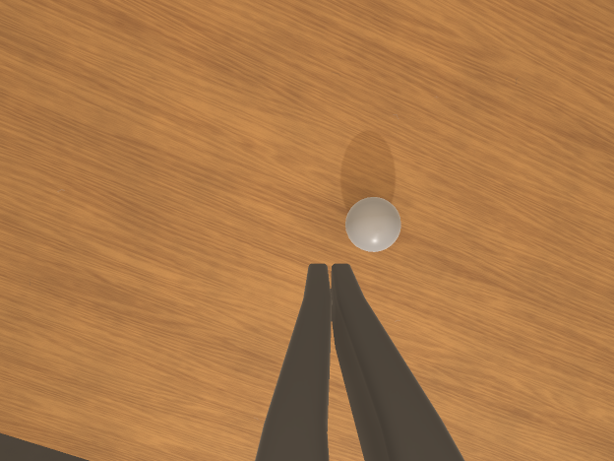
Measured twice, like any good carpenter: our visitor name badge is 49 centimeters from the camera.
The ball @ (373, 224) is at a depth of 27 centimeters.
